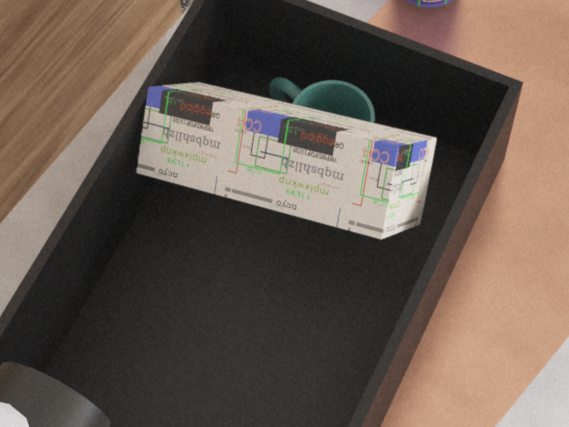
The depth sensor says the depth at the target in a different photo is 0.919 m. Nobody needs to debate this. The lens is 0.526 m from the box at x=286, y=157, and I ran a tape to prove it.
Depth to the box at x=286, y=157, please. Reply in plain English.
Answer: It's 0.526 m, as stated.
